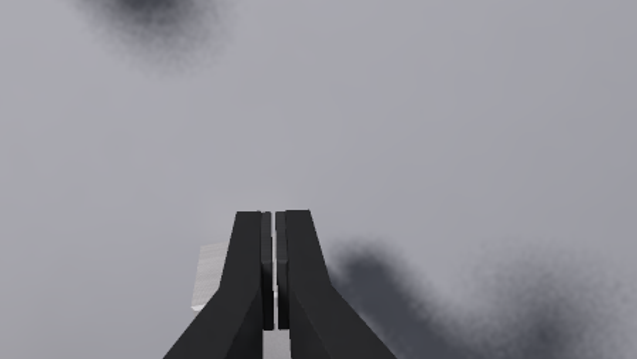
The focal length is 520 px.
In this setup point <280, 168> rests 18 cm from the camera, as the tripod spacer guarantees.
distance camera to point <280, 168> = 18 cm
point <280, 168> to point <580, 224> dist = 12 cm
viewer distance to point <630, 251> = 21 cm
